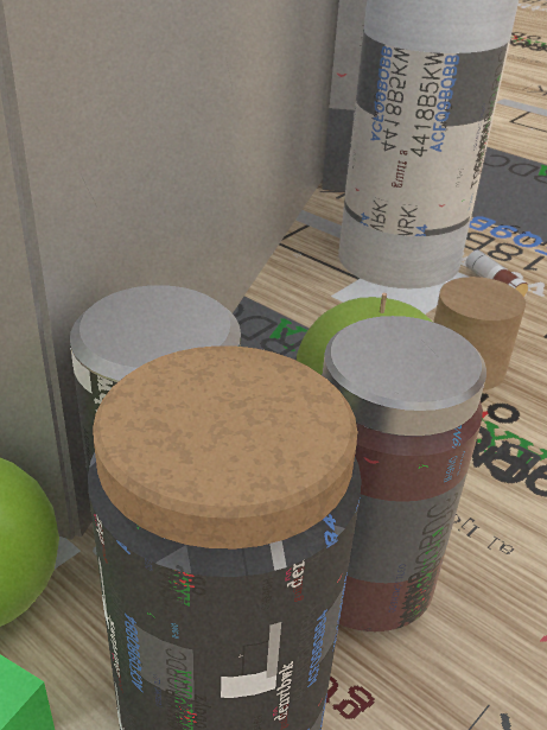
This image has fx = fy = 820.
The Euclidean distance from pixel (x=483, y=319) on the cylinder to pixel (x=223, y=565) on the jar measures 300 mm.
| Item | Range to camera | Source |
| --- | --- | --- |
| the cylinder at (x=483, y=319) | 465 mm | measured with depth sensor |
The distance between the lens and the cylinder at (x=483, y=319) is 465 mm.
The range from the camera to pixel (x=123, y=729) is 282 mm.
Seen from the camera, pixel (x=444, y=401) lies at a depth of 278 mm.
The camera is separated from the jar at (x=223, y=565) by 203 mm.
